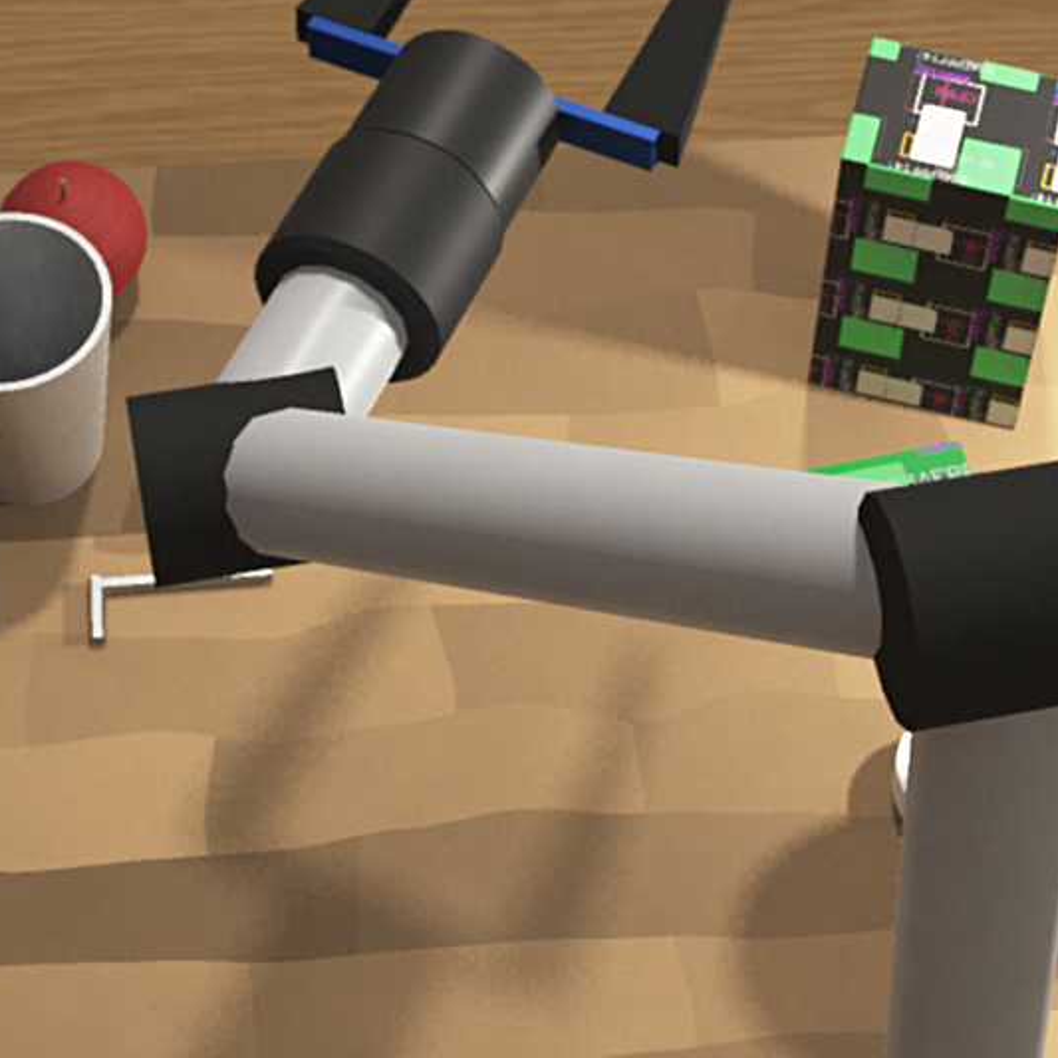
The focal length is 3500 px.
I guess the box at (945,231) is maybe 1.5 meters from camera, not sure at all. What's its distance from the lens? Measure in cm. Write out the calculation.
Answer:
Actual size ≈ 8.9 cm
Opposite edges: (833, 207), (1054, 258)
Apparent size = sqrt((1054 - 833)^2 + (258 - 207)^2) = 227 px
Depth = focal length * actual size / apparent size = 3500 * 8.9 / 227 = 137.2 cm
